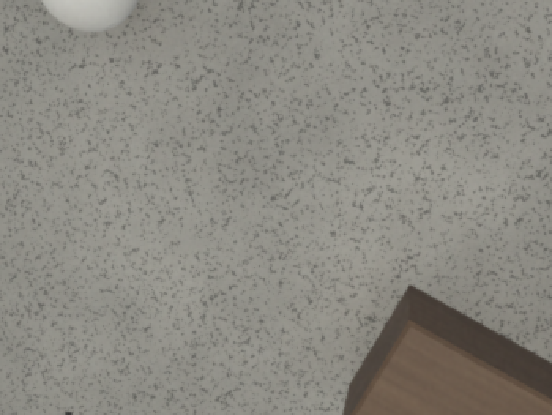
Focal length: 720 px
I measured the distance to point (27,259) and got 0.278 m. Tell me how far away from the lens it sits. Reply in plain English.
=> It's 0.278 m away.
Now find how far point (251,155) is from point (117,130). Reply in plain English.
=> It comes to 0.05 m.
